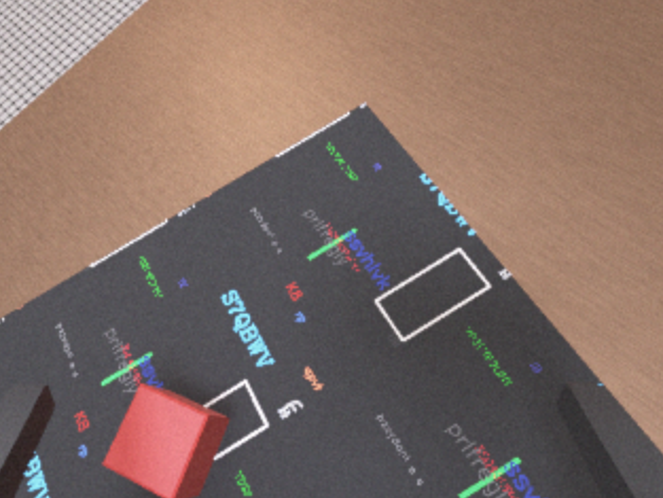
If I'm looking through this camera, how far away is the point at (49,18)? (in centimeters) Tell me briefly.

Maybe 155.1 cm.

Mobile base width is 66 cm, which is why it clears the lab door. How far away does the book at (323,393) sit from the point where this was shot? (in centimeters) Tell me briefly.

Maybe 16.3 cm.

